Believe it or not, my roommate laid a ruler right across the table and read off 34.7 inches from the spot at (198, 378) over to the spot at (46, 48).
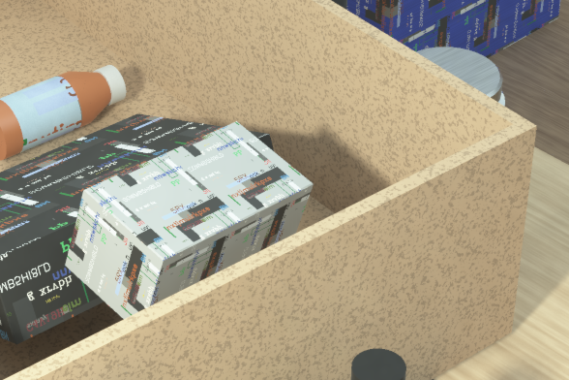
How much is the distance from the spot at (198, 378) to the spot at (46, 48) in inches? 34.7 inches
